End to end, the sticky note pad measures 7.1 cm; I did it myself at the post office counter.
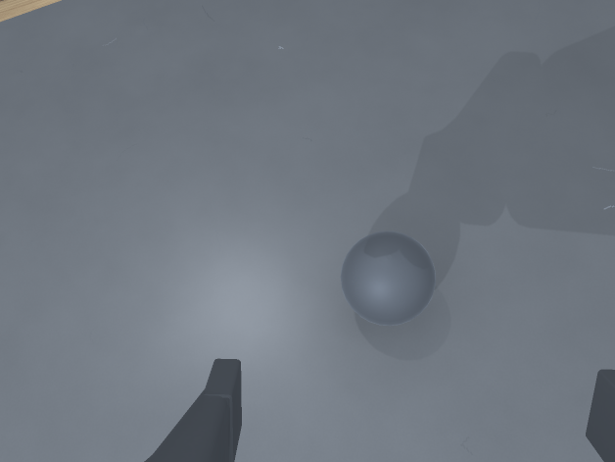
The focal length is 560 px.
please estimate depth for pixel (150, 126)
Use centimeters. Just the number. 34.1
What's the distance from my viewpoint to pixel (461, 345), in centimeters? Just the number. 25.7
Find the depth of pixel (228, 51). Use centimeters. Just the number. 36.5
